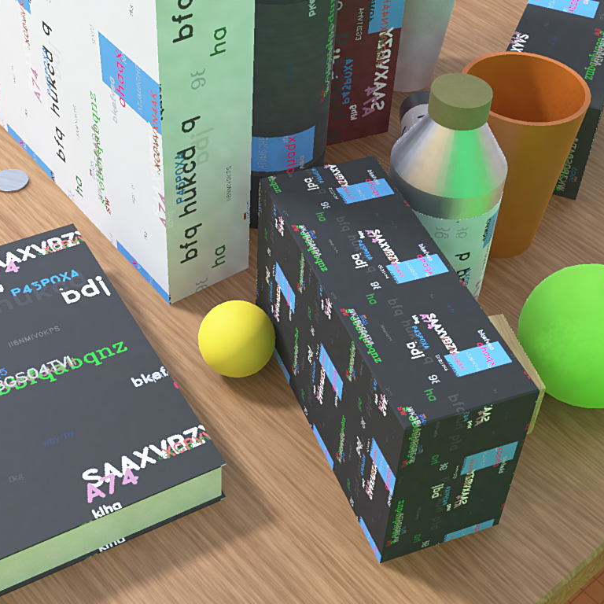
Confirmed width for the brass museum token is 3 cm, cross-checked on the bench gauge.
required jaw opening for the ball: 3.9 cm
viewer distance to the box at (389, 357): 45.9 cm
